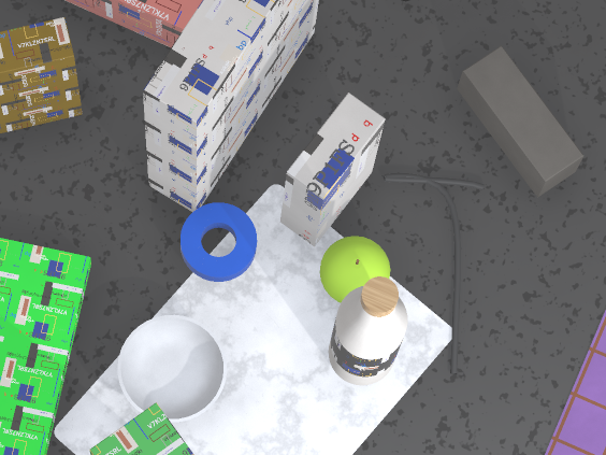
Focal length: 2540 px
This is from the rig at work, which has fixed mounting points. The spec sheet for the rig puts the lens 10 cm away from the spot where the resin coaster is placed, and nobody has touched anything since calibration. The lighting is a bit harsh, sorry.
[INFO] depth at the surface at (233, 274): 228 cm
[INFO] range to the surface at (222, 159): 228 cm
